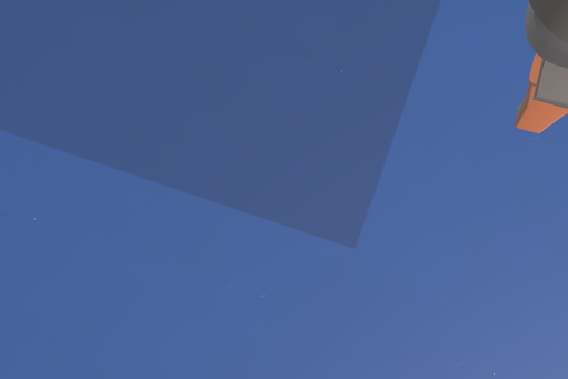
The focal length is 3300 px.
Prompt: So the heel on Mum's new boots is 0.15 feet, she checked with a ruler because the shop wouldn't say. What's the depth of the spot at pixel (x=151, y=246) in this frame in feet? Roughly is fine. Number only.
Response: 7

